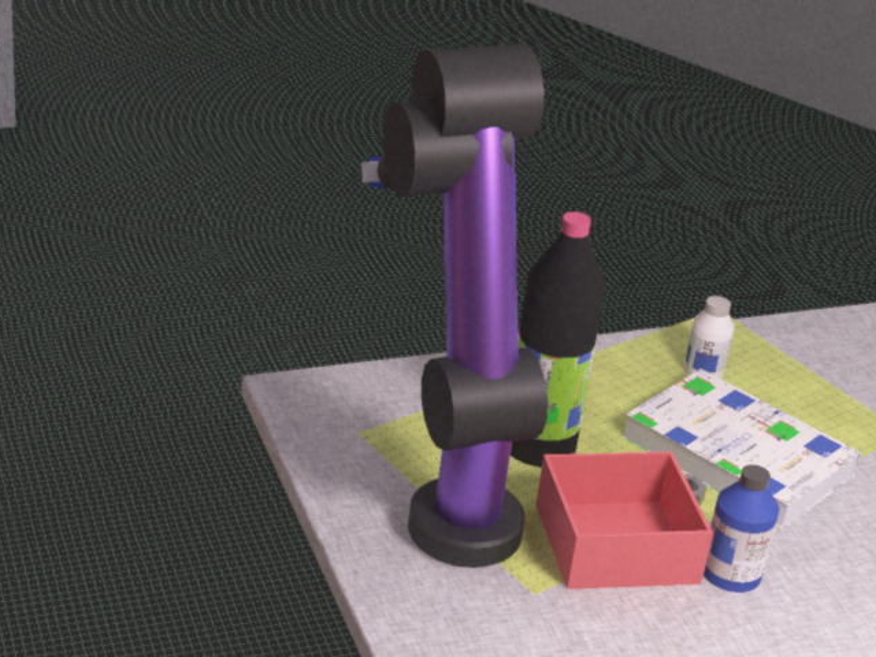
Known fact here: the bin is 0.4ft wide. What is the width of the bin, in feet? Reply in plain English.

Width-wise, the bin comes in at 0.4ft.

